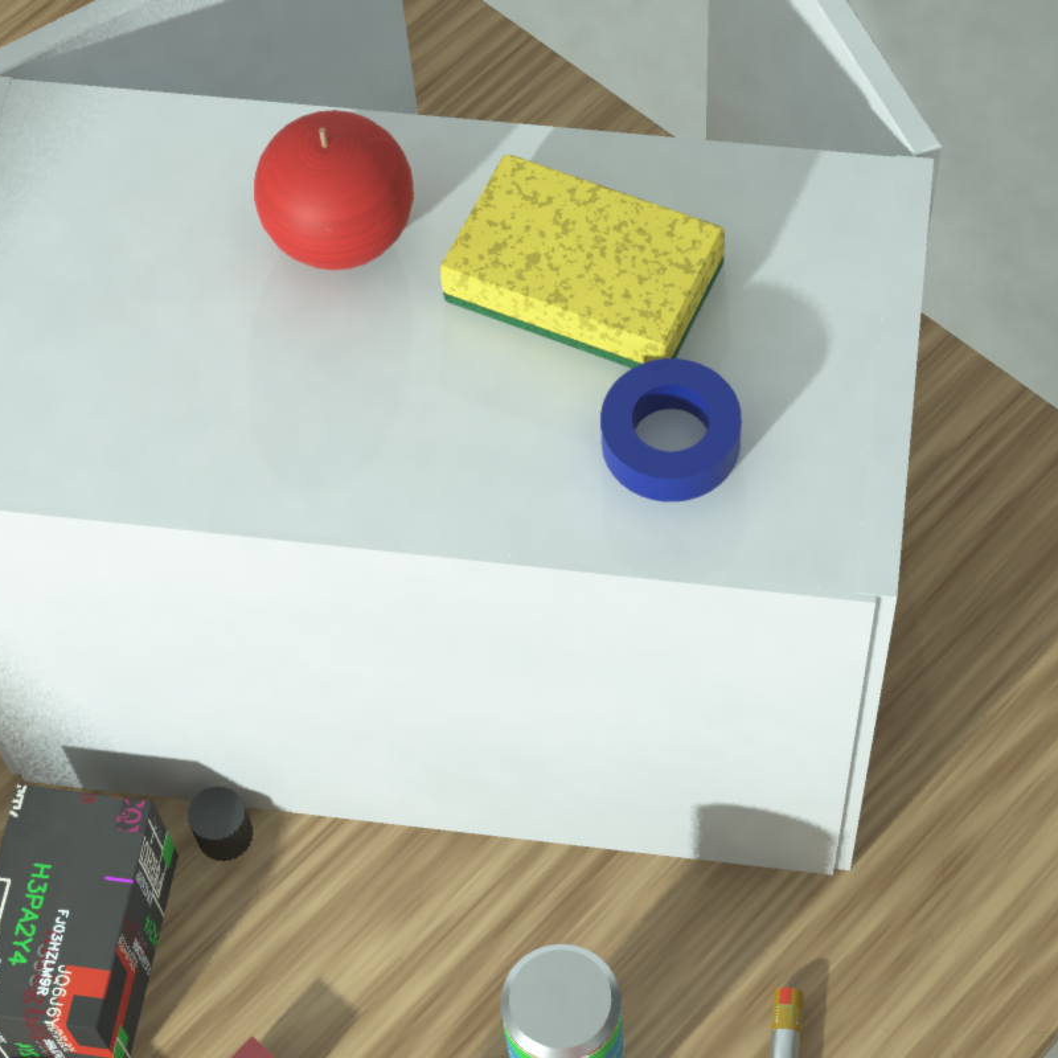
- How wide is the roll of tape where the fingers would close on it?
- approximately 5.7 cm
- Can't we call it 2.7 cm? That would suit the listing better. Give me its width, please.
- approximately 5.7 cm
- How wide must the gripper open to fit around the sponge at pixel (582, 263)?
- approximately 7.2 cm
